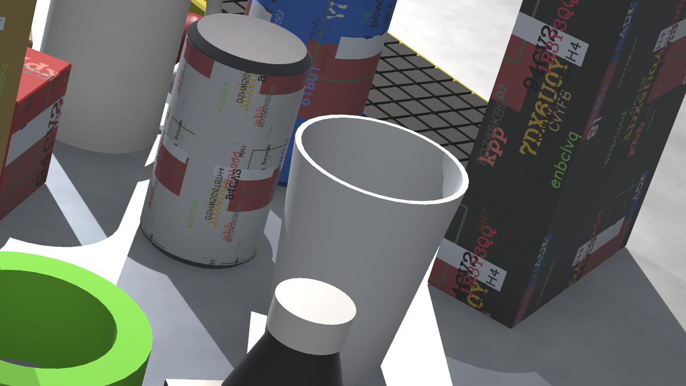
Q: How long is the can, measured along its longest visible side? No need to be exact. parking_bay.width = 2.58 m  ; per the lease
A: 0.13 m
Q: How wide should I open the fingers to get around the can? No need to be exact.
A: 0.06 m
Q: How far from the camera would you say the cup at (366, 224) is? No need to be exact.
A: 0.84 m
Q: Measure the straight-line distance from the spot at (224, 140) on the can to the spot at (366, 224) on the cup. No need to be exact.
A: 0.12 m
